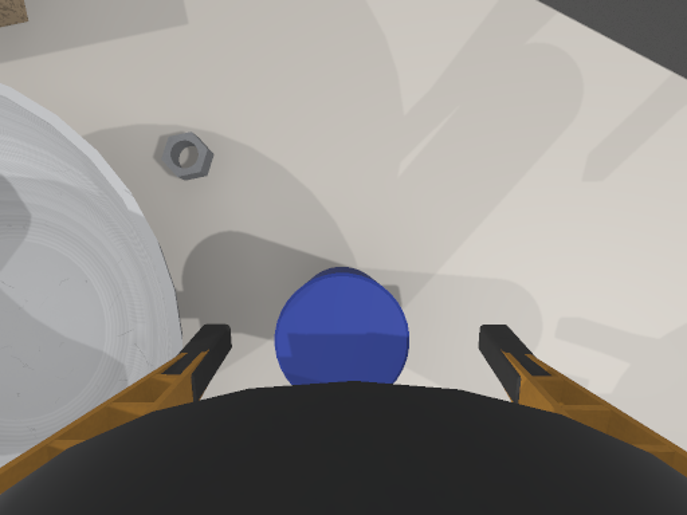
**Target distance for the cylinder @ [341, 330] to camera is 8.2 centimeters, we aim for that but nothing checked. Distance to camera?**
I'd estimate 11 centimeters.

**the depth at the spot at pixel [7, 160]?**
It's roughly 14.6 centimeters from the lens.

